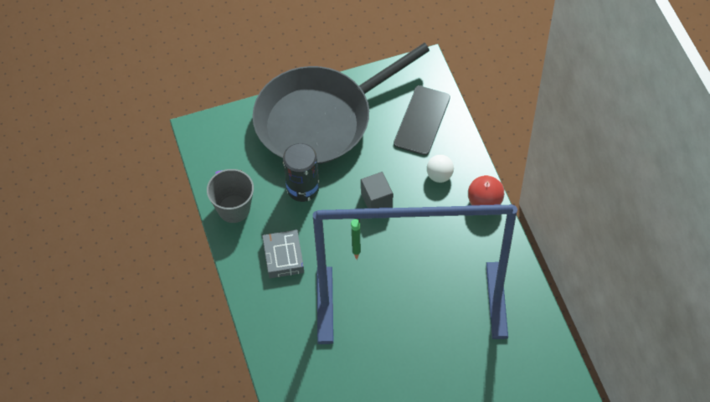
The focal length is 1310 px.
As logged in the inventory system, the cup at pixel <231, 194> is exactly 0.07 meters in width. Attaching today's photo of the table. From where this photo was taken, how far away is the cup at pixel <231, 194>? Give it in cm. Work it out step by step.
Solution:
Actual size = 7.0 cm (your figure)
Edges: (208, 195), (252, 195)
Apparent size = 252 − 208 = 44 px
Distance = focal length × actual size ÷ apparent size = 1310 × 7.0 ÷ 44 = 208.4 cm
